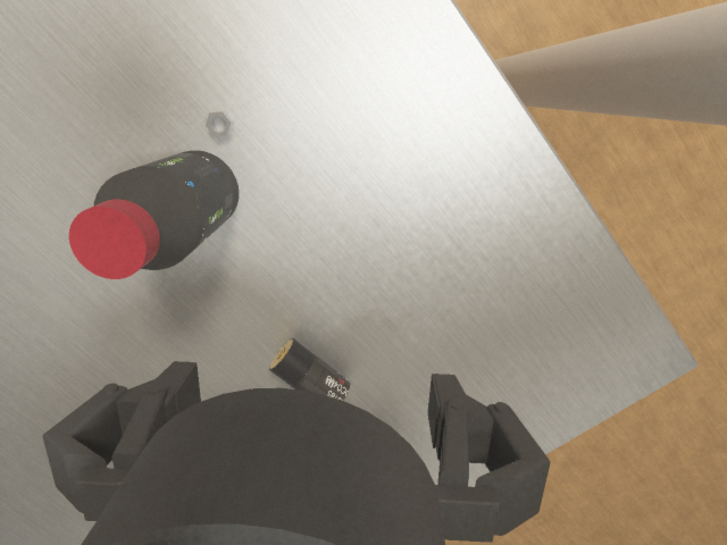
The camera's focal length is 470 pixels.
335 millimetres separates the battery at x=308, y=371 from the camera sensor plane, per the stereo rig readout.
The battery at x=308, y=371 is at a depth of 335 millimetres.
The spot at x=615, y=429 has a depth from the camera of 1667 millimetres.
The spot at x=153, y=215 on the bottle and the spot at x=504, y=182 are 215 millimetres apart.
